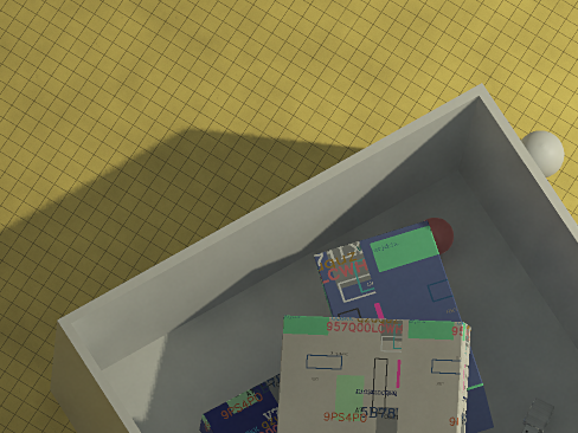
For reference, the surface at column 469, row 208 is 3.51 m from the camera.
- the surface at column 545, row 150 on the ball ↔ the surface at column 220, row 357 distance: 0.24 m
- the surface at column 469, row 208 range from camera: 3.51 m
